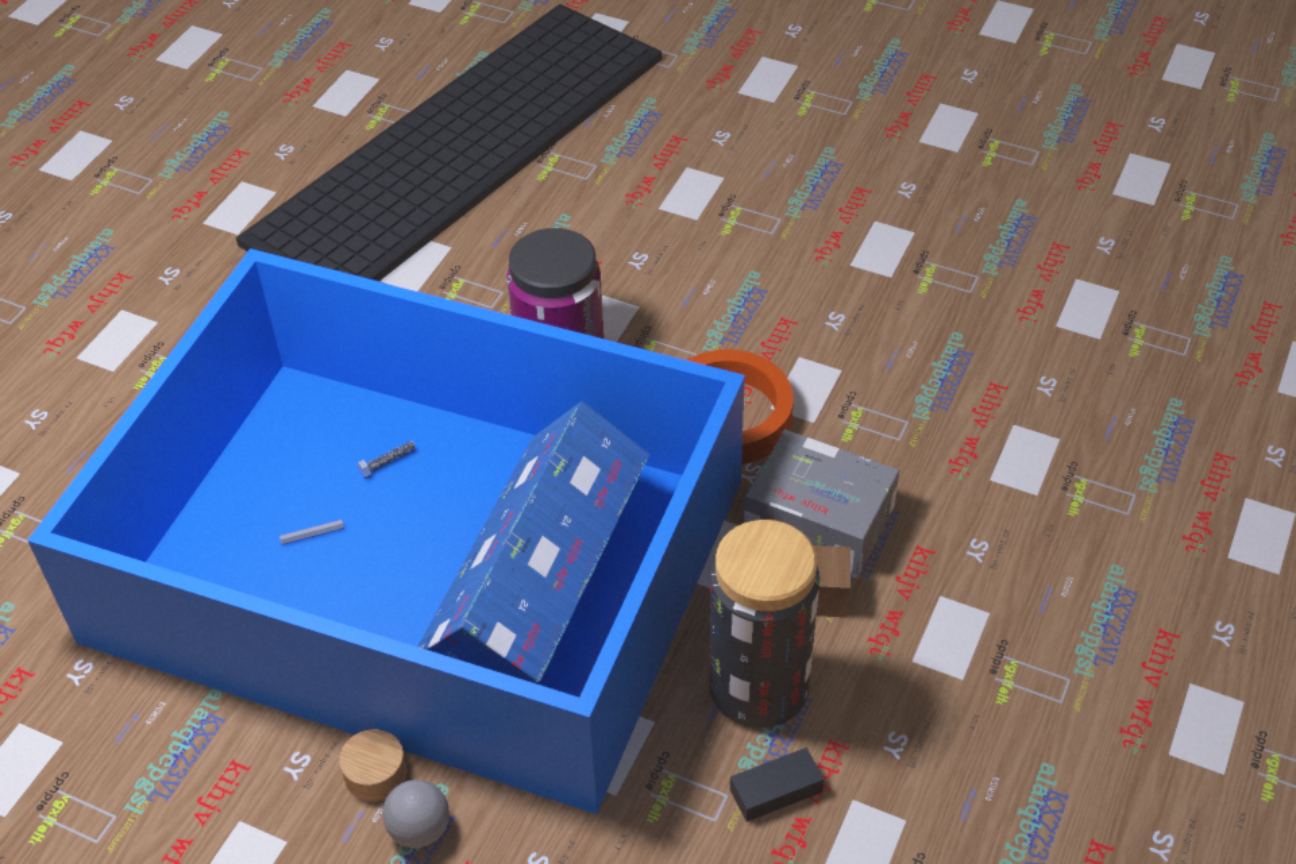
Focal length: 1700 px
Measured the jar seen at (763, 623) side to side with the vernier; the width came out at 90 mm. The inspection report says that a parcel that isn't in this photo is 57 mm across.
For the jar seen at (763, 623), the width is 90 mm.
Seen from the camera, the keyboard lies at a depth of 2105 mm.
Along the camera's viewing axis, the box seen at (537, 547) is 1576 mm out.
